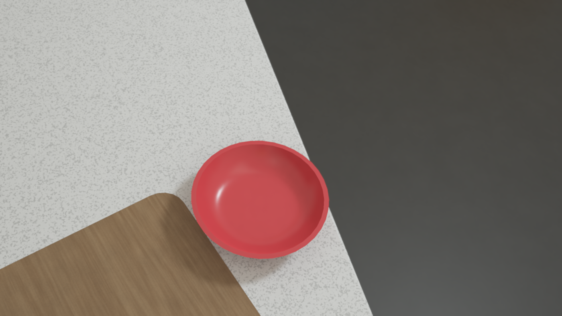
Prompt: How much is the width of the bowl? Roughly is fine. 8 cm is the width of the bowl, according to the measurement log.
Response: 8 cm

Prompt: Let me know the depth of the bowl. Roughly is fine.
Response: 32 cm

